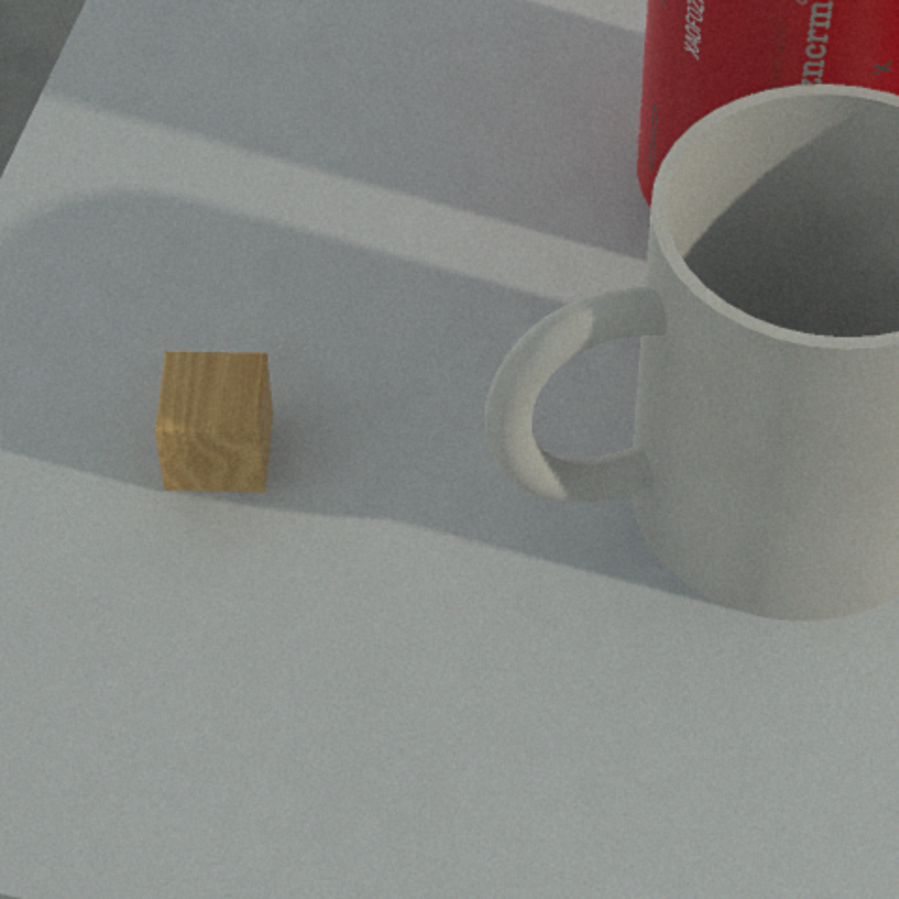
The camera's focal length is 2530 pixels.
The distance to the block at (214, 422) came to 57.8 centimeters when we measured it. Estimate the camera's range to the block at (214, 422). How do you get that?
Depth = 57.8 cm (given)
Answer: 57.8 cm
